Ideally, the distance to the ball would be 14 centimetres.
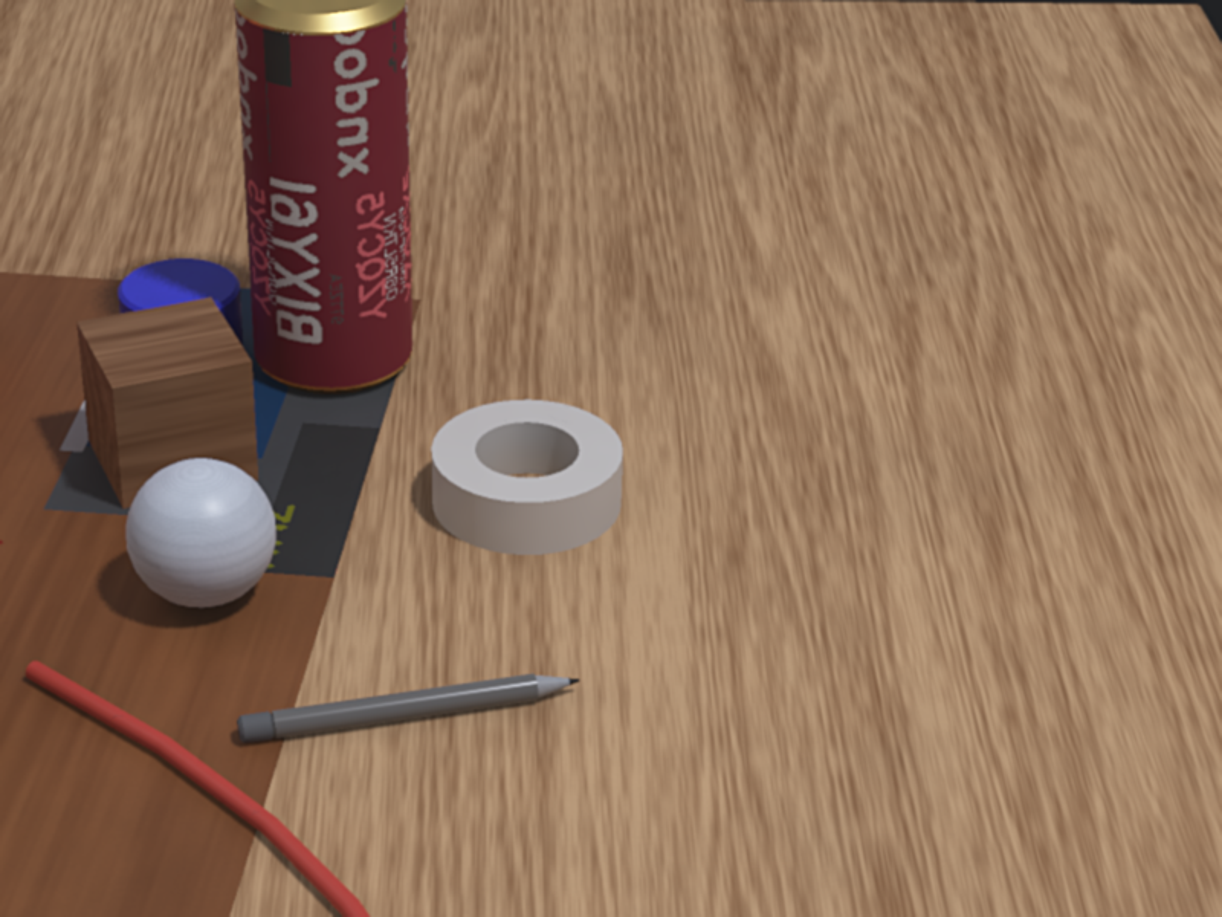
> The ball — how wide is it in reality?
4.2 centimetres
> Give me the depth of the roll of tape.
77.5 centimetres
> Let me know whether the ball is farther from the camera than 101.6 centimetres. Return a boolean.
False
